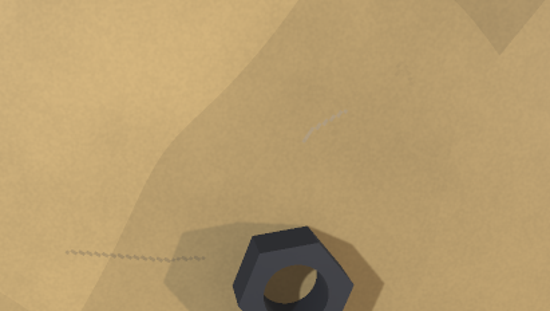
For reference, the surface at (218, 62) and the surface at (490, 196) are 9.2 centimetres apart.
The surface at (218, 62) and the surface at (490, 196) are 9.2 centimetres apart.
